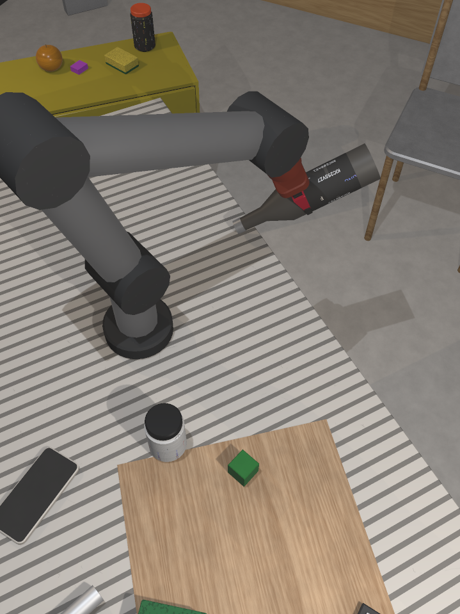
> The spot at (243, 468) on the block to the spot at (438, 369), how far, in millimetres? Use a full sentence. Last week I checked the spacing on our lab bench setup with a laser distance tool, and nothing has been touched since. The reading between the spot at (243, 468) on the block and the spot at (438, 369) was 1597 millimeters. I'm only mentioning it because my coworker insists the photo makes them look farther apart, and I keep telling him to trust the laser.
The vector from the spot at (243, 468) on the block to the spot at (438, 369) has a length of 1597 millimeters.
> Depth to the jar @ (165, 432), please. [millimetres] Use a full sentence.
The camera depth at the jar @ (165, 432) is 1086 millimeters.
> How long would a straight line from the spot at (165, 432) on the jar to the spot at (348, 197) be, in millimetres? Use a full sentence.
Between the spot at (165, 432) on the jar and the spot at (348, 197), the distance is 2226 millimeters.
